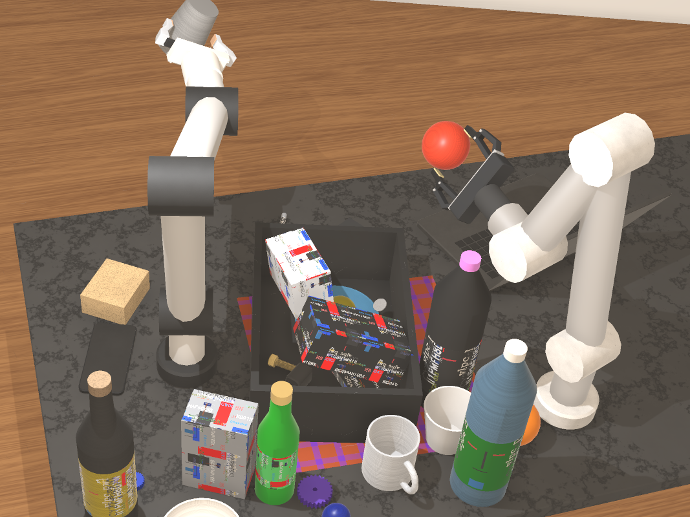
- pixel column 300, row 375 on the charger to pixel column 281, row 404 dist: 0.9 feet
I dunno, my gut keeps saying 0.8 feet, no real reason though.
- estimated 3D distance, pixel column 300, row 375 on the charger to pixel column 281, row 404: 0.9 feet
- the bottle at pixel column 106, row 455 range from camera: 4.9 feet
